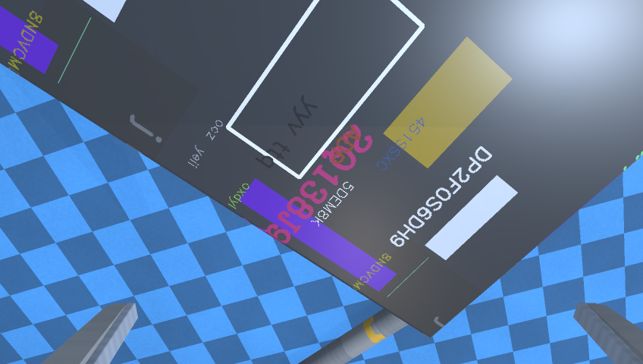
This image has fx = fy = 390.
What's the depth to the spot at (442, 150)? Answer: 0.061 meters.
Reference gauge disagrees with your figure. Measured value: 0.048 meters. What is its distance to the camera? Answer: 0.048 meters.
